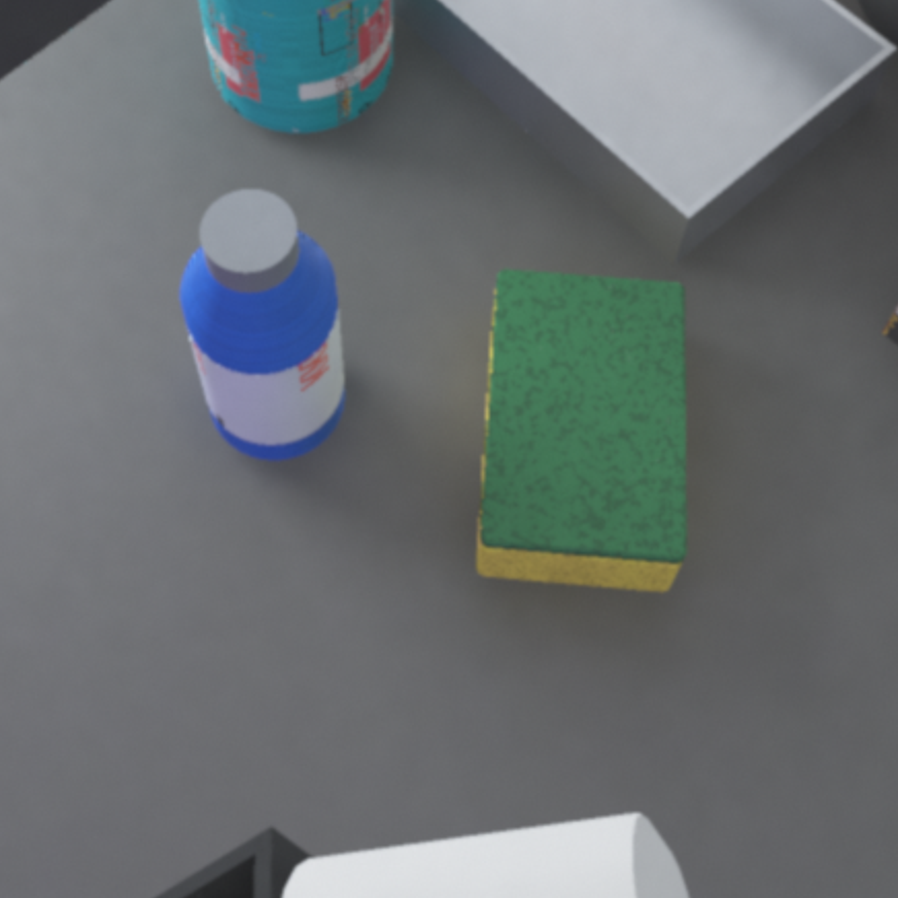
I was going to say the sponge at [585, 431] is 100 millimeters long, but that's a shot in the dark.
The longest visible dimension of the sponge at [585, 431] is 110 millimeters.
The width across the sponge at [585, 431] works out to 68 millimeters.
